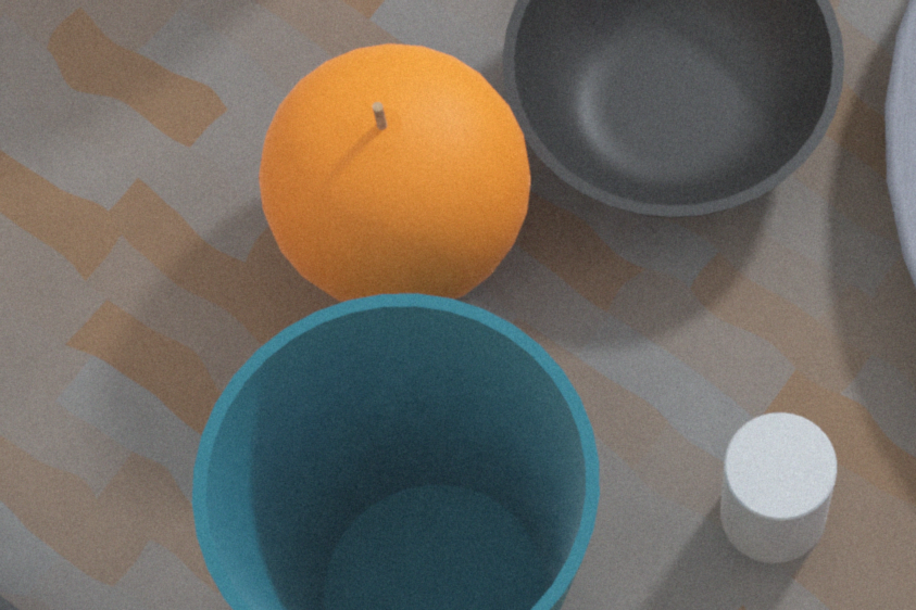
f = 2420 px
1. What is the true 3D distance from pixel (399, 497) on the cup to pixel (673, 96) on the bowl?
13.2 cm
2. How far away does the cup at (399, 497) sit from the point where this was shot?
61 cm
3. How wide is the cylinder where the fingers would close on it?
2.6 cm
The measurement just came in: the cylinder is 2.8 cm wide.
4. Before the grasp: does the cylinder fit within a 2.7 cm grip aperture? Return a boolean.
false
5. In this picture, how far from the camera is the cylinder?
61.7 cm
